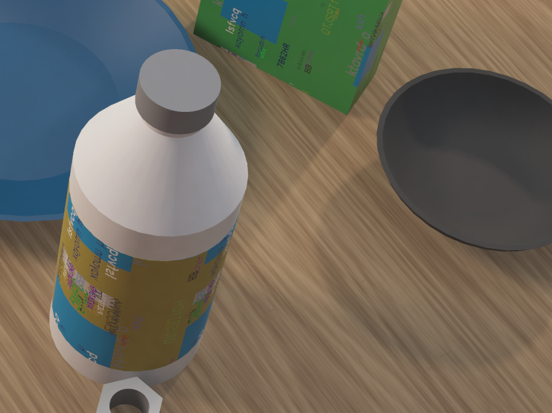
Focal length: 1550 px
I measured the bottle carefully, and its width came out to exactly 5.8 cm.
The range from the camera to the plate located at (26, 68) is 66.2 cm.
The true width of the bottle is 5.8 cm.
